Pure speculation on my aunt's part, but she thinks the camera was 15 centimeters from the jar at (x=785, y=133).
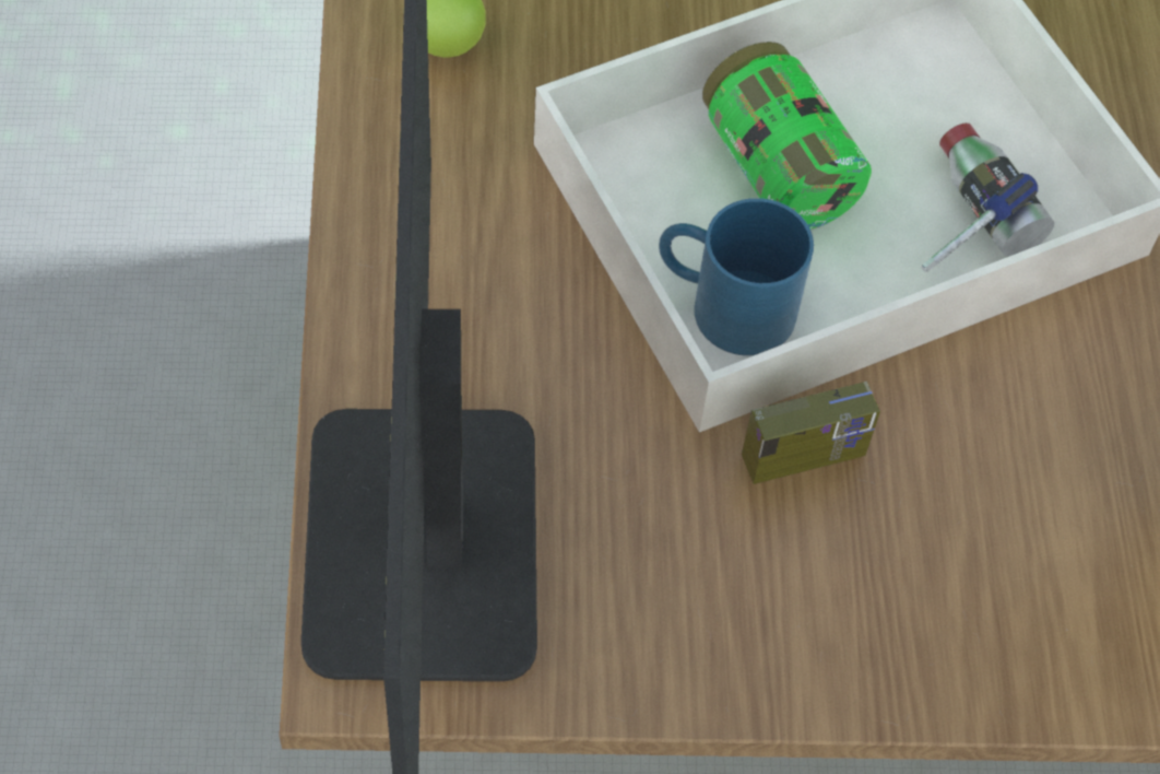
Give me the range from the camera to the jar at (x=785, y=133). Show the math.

Real size ~ 8.4 cm
Opposite edges: (739, 166), (829, 105)
Size in pixels = sqrt((829 - 739)**2 + (166 - 105)**2) = 109 px
Focal length ~ 2090 px
Distance from the camera = focal length * real size / size in pixels = 2090 * 8.4 / 109 = 161.1 cm
